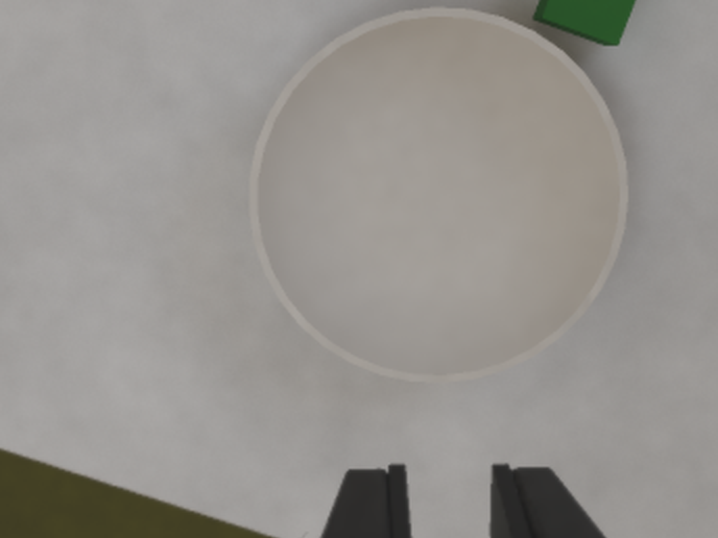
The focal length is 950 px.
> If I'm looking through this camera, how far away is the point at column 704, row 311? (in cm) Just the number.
37.9
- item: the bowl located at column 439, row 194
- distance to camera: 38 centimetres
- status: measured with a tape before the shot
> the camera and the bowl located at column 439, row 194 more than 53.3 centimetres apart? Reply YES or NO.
NO
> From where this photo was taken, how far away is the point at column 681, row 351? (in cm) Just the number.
39.9
